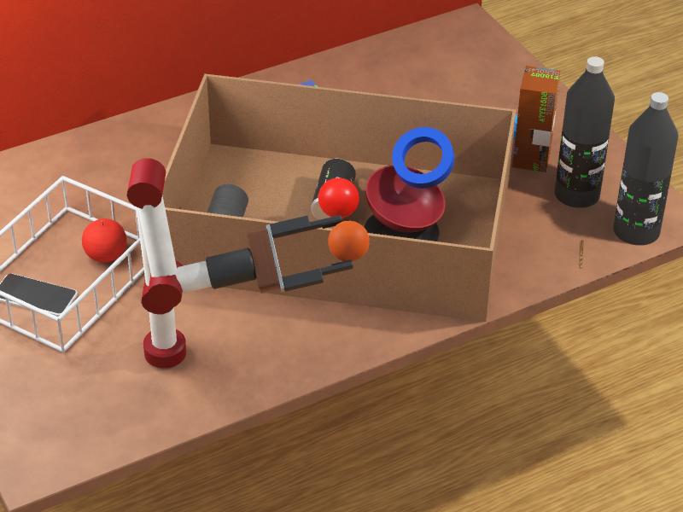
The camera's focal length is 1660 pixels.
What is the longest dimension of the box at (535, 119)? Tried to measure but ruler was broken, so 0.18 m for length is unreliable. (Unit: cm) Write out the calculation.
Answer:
Depth ≈ 320.0 cm
Edges: (529, 169), (541, 68)
Apparent span = √((541 − 529)² + (169 − 68)²) = 102 px
Physical span = depth × apparent span ÷ focal length = 320.0 × 102 ÷ 1660 = 19.7 cm
